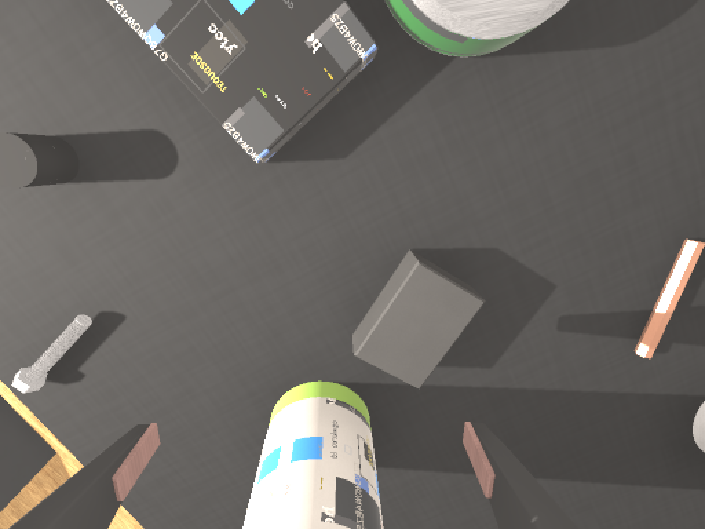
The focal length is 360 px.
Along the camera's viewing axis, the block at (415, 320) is 18.1 cm out.
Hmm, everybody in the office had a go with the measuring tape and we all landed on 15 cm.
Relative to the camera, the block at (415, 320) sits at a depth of 15 cm.
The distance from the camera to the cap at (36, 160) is 12.5 cm.
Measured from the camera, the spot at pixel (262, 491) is 12.8 cm away.
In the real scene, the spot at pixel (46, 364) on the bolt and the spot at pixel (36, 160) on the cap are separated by 9.4 cm, point to point.
